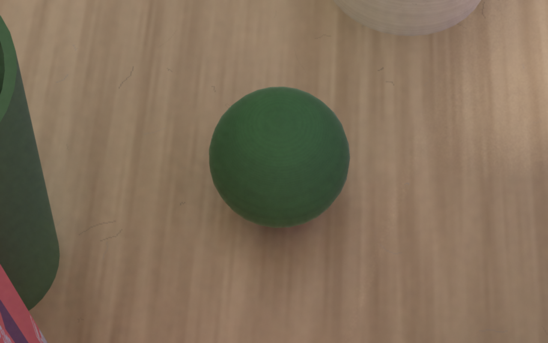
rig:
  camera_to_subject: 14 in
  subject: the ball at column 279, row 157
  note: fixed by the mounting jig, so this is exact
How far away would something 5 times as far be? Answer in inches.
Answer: 70
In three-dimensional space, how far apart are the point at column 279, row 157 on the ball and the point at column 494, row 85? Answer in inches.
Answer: 4.8
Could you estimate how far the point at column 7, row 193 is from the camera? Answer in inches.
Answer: 11.9
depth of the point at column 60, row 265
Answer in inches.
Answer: 15.4
